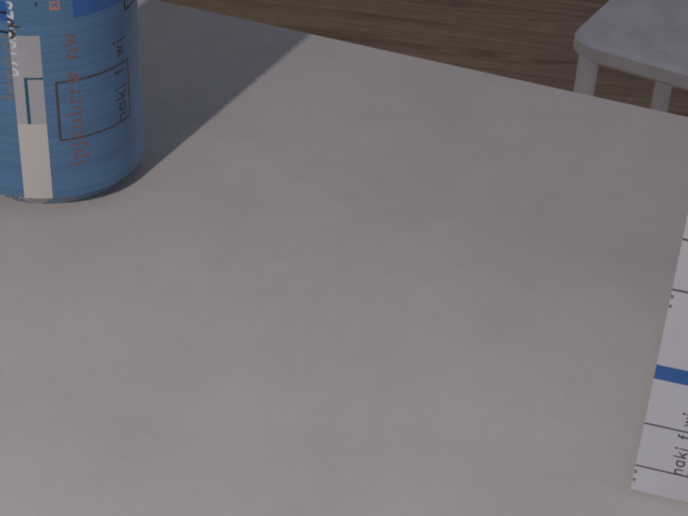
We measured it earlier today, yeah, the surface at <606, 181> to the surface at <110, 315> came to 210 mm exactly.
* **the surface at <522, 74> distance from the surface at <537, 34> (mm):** 202
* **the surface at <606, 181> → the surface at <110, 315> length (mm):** 210
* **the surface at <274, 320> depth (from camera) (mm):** 507
